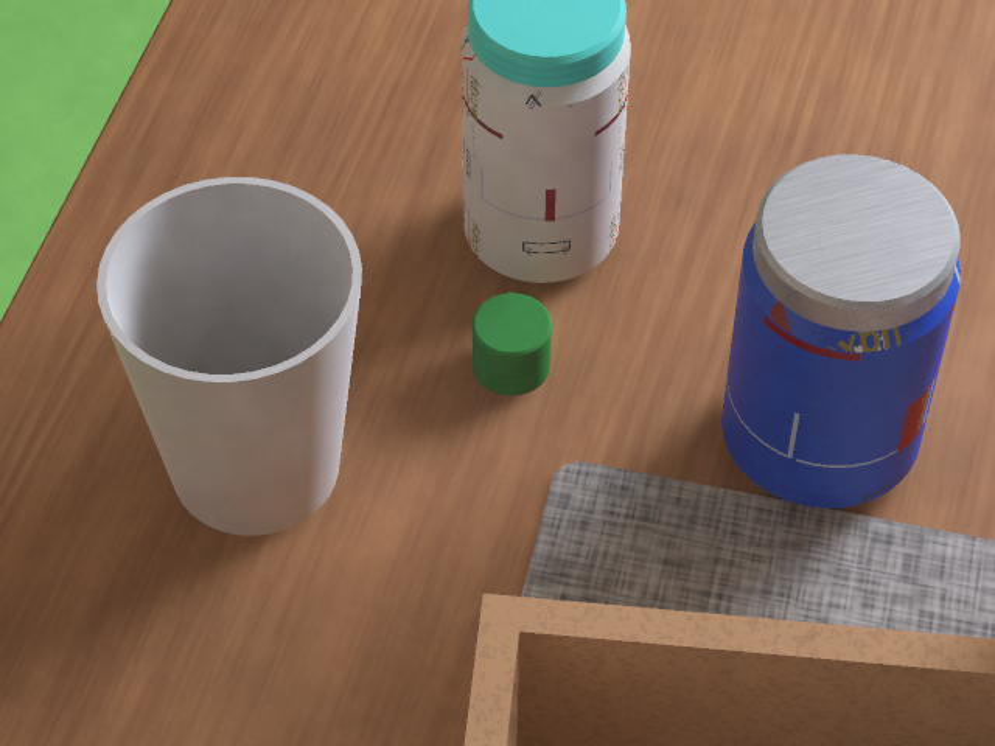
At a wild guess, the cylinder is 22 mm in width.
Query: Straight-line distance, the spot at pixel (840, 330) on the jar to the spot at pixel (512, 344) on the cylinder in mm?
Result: 141
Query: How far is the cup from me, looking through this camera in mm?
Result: 860
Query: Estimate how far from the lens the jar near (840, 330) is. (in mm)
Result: 785
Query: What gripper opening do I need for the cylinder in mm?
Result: 28
